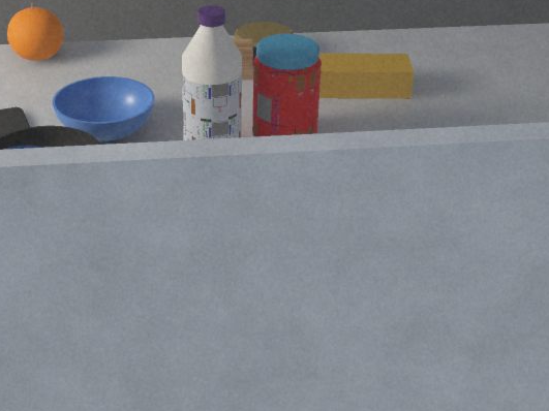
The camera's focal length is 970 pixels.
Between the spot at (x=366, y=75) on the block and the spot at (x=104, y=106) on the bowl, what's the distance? 340 mm
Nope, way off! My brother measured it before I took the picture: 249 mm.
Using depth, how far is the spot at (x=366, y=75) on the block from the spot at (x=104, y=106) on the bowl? 249 mm
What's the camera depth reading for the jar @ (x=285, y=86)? 817 mm
